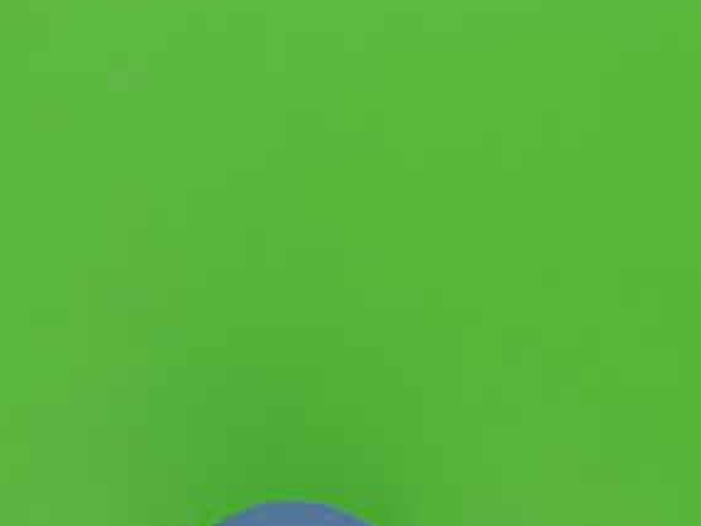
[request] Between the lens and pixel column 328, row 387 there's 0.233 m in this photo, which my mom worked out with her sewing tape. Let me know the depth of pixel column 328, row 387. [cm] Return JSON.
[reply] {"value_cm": 23.3}
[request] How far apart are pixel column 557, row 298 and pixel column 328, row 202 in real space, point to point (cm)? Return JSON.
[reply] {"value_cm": 5.1}
